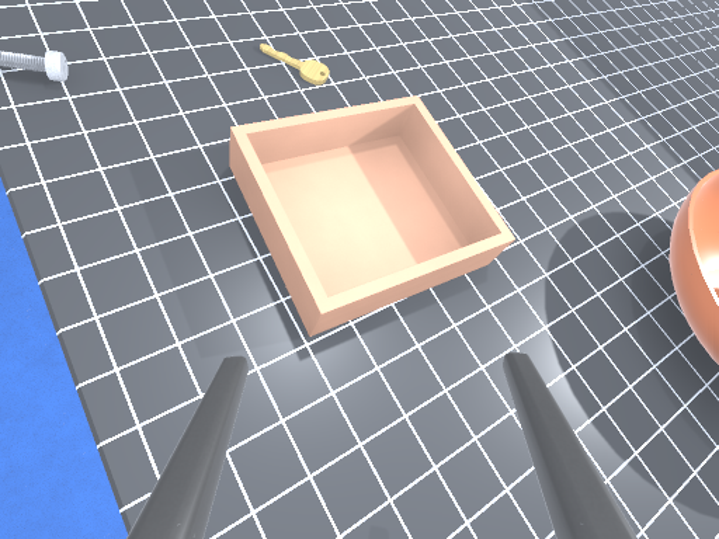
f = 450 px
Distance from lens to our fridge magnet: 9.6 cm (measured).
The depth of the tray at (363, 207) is 27 cm.
